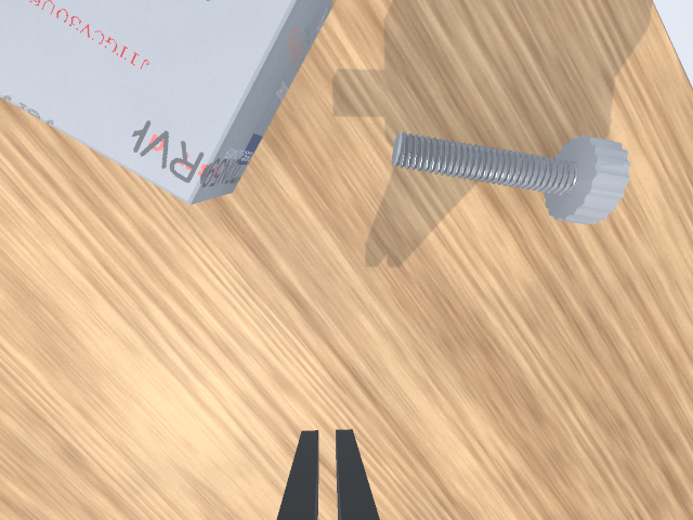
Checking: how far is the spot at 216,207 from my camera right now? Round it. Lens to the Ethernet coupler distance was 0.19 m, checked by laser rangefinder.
about 0.15 m

